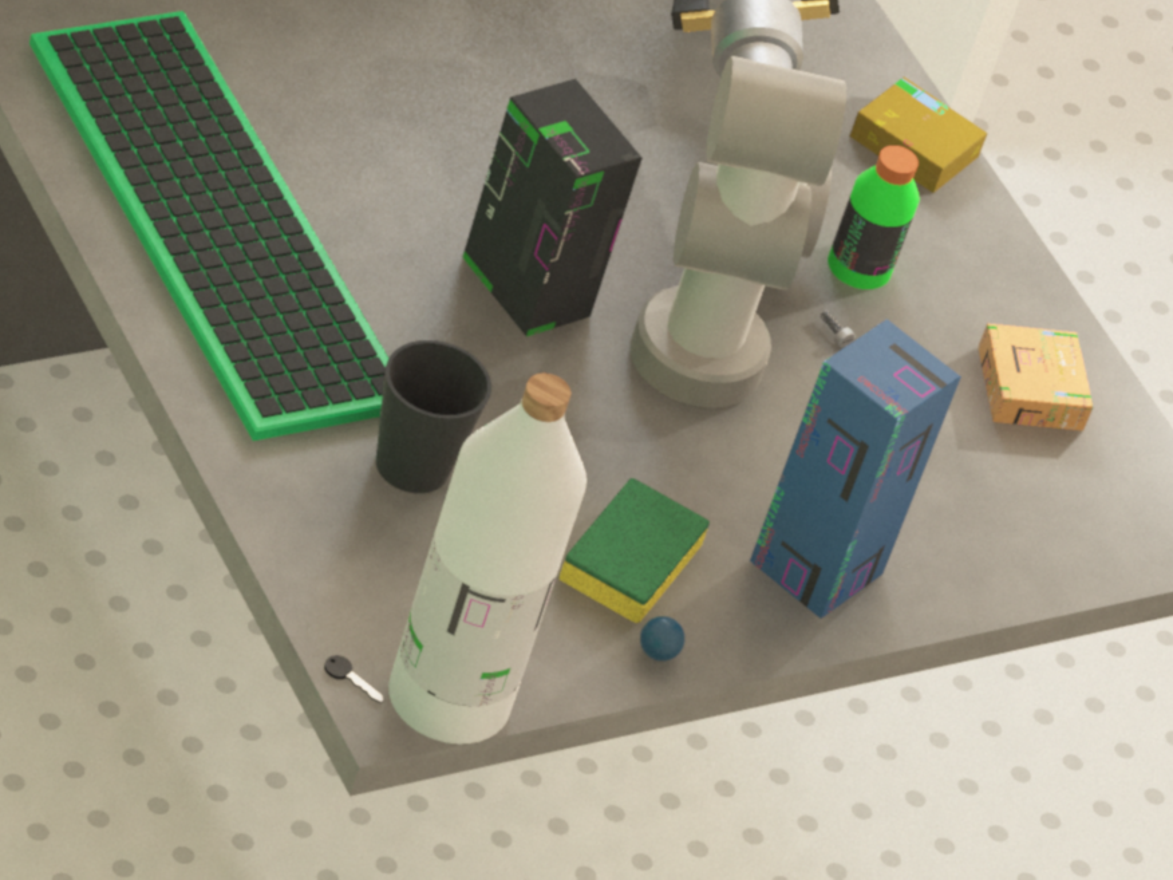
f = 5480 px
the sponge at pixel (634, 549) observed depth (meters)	3.95
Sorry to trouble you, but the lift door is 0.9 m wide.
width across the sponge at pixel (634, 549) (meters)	0.07
